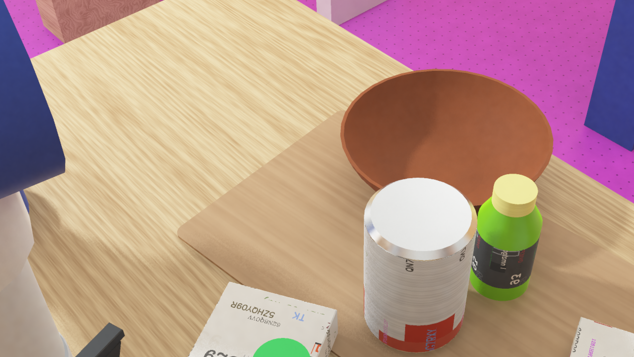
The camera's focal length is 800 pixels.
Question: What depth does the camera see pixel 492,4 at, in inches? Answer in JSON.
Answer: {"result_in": 103.3}

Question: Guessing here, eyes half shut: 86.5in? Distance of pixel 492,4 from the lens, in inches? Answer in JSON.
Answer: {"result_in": 103.3}

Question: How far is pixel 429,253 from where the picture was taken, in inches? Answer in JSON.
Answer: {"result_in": 19.5}

